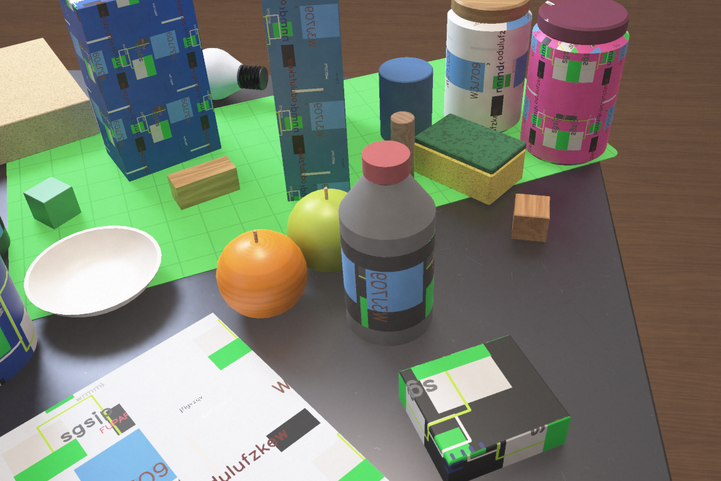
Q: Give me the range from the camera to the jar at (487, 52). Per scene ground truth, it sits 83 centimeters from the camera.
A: The depth is 83 centimeters.
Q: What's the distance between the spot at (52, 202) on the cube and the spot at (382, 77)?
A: It comes to 39.8 centimeters.
